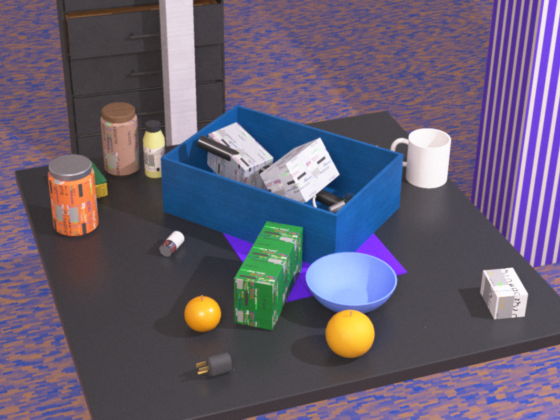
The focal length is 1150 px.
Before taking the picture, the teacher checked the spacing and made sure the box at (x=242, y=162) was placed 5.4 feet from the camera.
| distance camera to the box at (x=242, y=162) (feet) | 5.4 |
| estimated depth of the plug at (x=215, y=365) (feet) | 4.5 |
